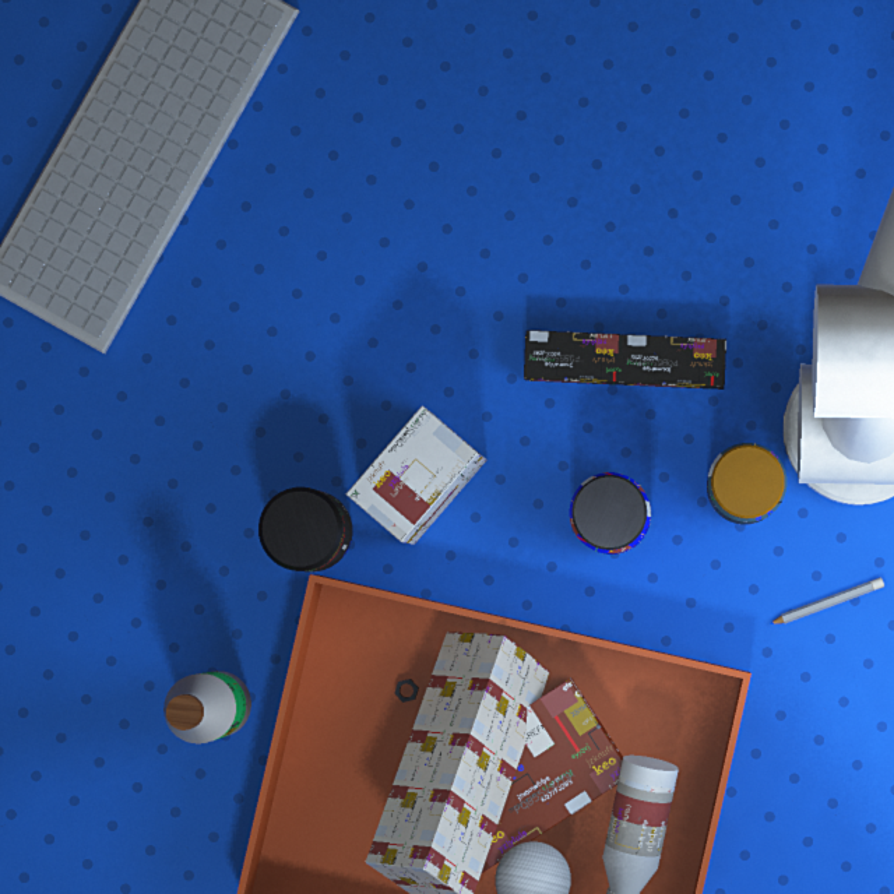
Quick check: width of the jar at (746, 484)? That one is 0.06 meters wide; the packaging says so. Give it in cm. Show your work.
Real size = 6.0 cm, as given
There's nothing to calculate: the width is 6.0 cm.
